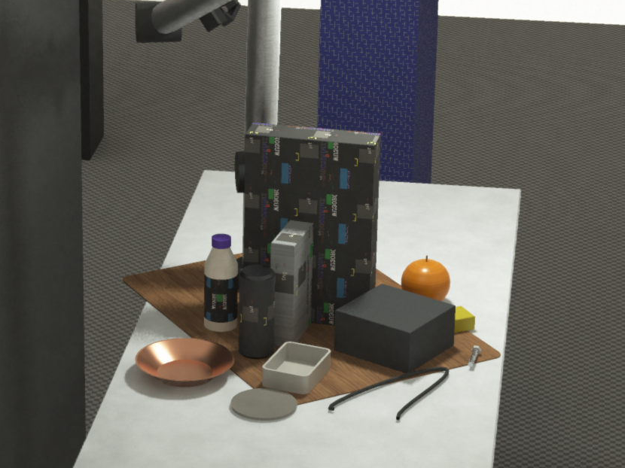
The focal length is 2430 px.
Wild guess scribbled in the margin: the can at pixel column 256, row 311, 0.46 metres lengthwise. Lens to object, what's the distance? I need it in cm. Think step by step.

Real size ≈ 14.1 cm
Endpoints: (256, 265), (256, 358)
Size in the image = 358 − 265 = 93 px
Depth = focal length × real size ÷ size in the image = 2430 × 14.1 ÷ 93 = 368.4 cm
